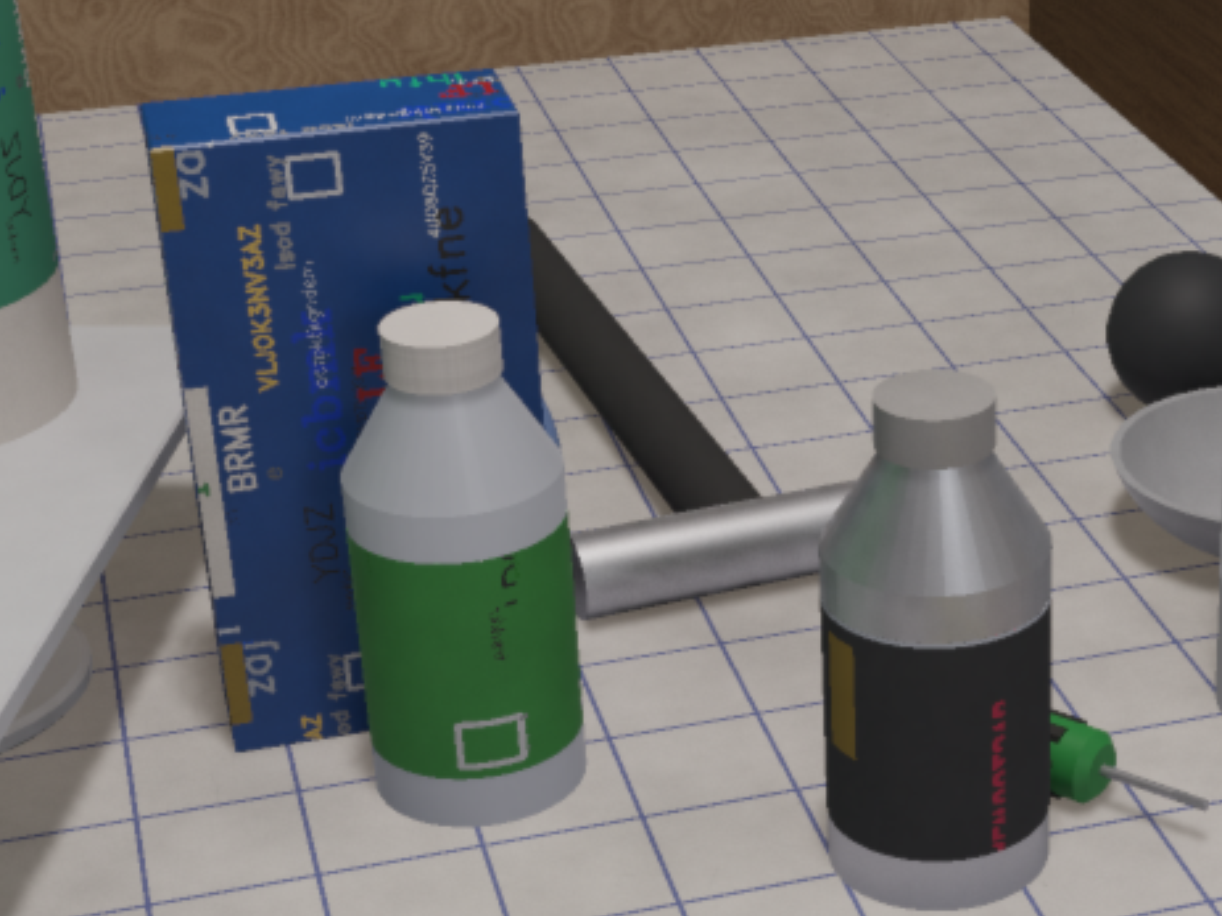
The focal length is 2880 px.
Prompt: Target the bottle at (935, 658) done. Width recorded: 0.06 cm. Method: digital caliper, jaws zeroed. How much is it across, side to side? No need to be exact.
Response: That 0.06 cm doesn't fit this picture. I'd estimate 0.06 metres.

